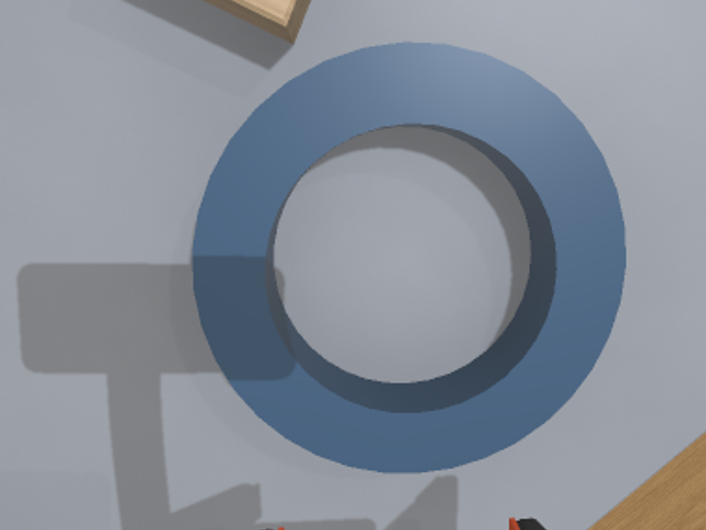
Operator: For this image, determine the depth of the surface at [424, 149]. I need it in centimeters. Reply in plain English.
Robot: The surface at [424, 149] sits about 19 cm away.
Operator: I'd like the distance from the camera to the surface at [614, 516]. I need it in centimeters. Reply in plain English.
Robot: Approximately 123 cm.
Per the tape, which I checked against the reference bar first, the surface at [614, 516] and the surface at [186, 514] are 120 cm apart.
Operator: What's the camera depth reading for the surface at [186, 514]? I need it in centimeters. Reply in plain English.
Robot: 20 cm.
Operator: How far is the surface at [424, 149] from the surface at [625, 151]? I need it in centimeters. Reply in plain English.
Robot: I get 6 cm.
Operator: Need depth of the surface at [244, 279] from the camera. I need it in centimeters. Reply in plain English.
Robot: The camera is 16 cm from the surface at [244, 279].
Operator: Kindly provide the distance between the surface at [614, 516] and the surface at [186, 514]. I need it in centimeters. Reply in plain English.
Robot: I'll go with the given 120 cm.
